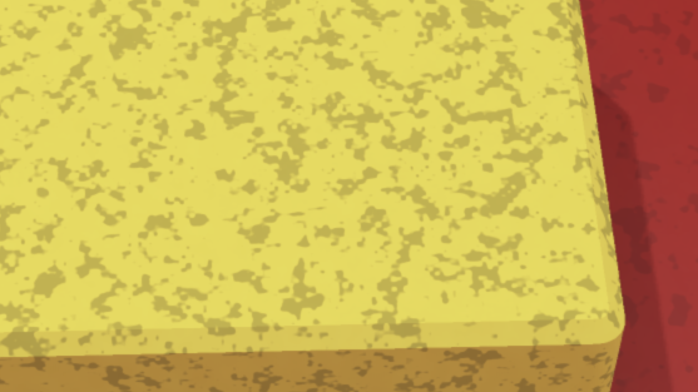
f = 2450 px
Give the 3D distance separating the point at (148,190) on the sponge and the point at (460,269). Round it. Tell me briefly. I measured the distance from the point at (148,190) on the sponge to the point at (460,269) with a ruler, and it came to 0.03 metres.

I get 0.03 metres.

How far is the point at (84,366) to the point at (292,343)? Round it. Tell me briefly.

It comes to 0.02 metres.

